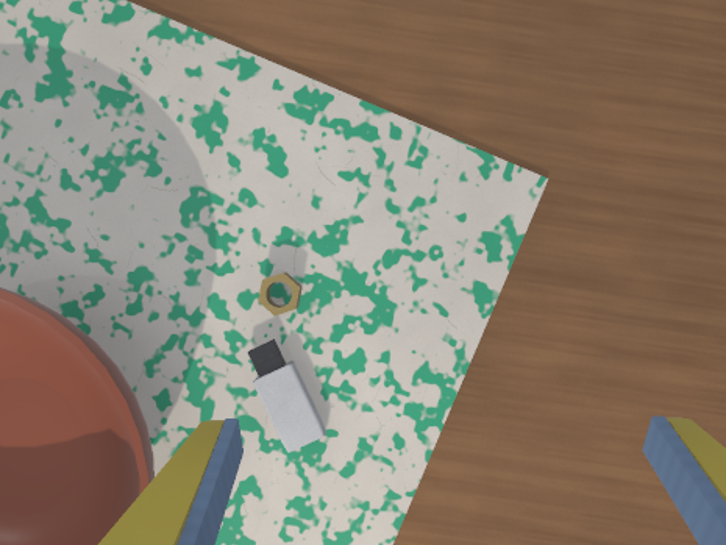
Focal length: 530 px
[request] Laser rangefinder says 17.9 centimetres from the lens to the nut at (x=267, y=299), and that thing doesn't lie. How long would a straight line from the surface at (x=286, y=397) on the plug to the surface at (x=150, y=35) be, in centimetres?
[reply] 13.1
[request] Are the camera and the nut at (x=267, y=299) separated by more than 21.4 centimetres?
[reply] No
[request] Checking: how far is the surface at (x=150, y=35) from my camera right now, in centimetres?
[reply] 18.3
